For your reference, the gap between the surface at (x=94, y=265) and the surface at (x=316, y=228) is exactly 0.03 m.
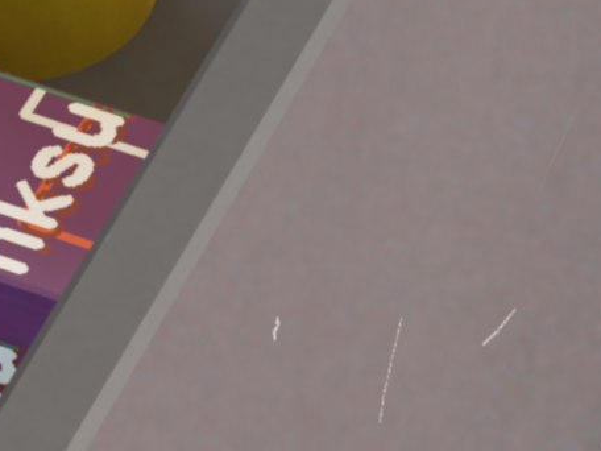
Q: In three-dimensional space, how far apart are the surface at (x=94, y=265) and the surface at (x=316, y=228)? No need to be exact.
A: 0.03 m
